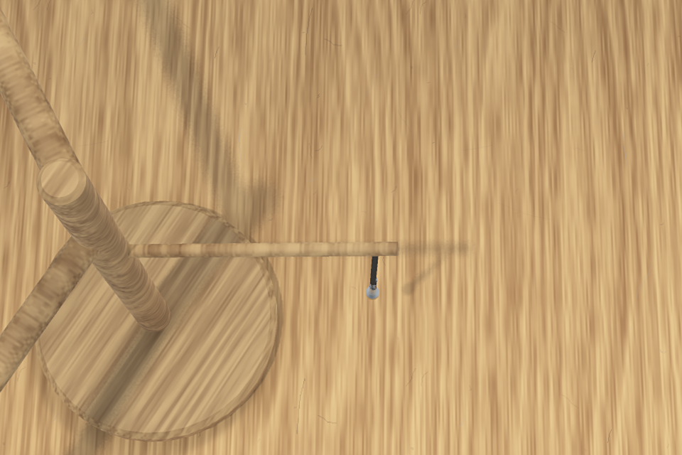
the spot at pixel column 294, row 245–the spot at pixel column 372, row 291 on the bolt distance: 7.4 cm.
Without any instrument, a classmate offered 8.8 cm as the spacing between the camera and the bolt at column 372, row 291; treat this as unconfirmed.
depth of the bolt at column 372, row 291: 55.2 cm.
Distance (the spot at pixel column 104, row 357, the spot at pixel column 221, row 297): 6.1 cm.
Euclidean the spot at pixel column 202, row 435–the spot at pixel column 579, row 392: 18 cm.
